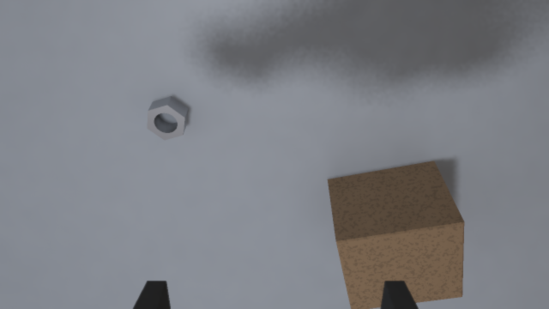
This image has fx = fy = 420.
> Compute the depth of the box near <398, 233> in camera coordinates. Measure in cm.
21
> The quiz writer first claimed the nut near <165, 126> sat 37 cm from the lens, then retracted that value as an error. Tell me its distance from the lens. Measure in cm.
23.2
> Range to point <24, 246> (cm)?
29.6
